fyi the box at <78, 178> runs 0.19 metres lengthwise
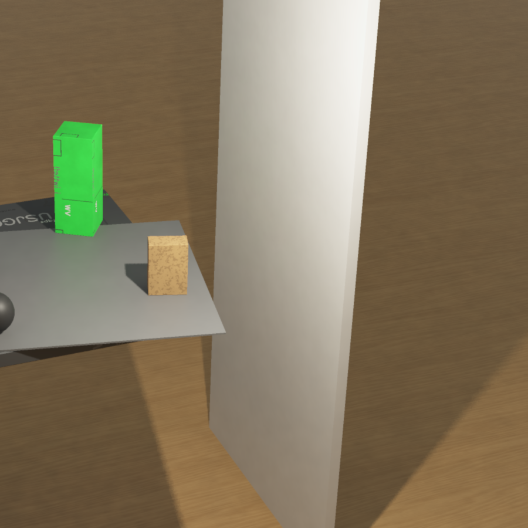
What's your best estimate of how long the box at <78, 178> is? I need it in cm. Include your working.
Real size ~ 19.0 cm (given)
No estimate is needed, so the answer is 19.0 cm.
